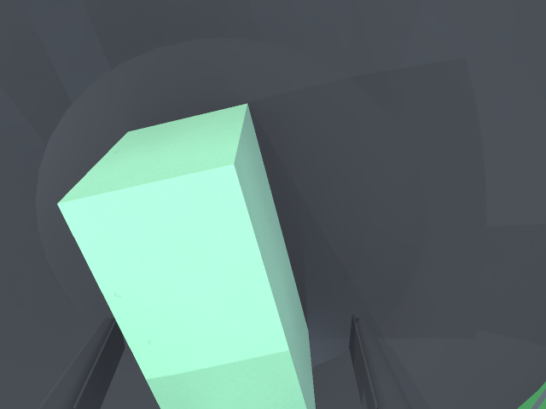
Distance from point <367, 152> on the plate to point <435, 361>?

76 mm

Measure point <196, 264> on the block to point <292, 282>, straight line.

52 mm

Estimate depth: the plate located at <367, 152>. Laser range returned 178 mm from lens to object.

178 mm

